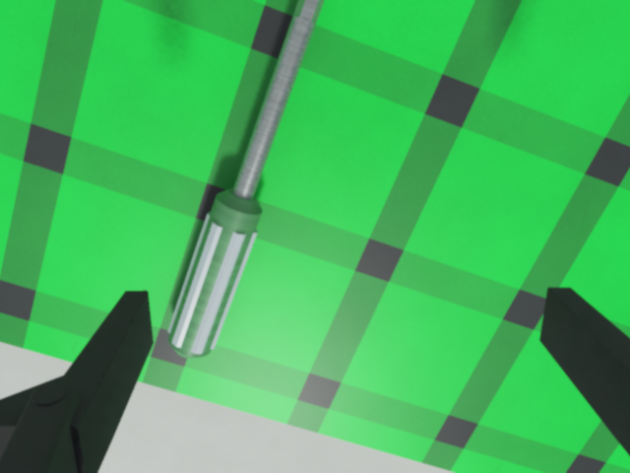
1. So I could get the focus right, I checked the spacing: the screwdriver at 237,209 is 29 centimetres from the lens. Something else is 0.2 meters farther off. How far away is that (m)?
0.49
